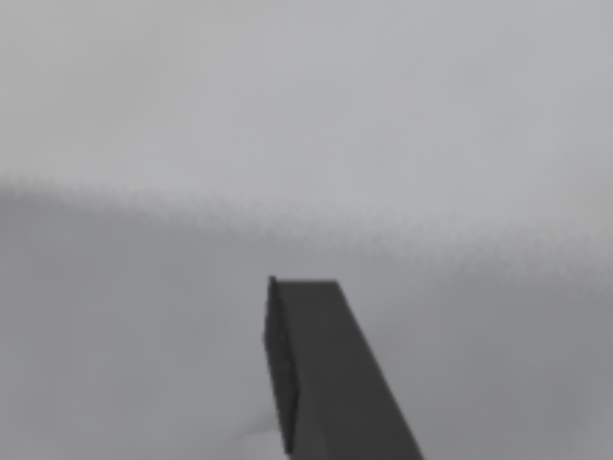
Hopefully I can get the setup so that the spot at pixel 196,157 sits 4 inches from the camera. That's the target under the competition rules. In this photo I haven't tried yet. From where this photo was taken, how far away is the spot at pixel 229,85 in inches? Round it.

8

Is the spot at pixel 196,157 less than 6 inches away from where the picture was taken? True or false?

False

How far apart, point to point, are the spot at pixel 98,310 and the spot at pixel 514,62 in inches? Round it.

3

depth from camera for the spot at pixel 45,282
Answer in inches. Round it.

8

